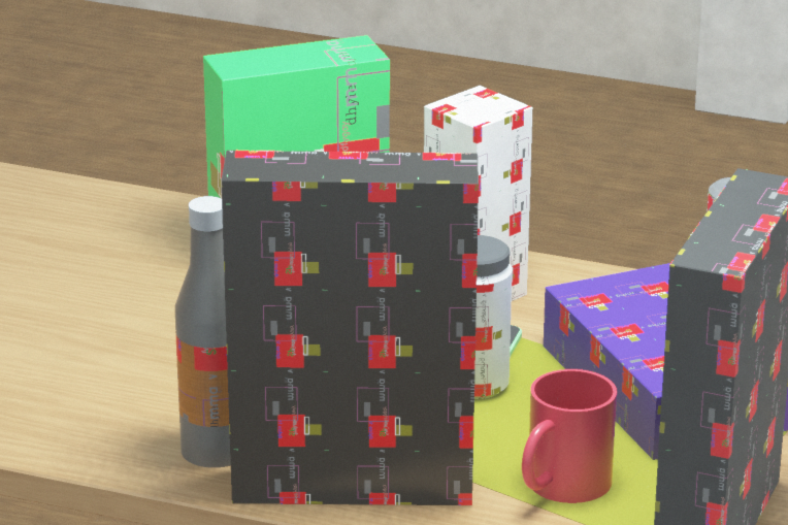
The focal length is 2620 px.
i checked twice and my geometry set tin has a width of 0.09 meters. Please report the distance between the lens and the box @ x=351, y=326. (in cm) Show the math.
Actual size ≈ 19.7 cm
Edge pixels: (226, 327), (474, 329)
Size in pixels = √((474 − 226)² + (329 − 327)²) = 248 px
Depth = focal length × actual size ÷ size in pixels = 2620 × 19.7 ÷ 248 = 208.1 cm
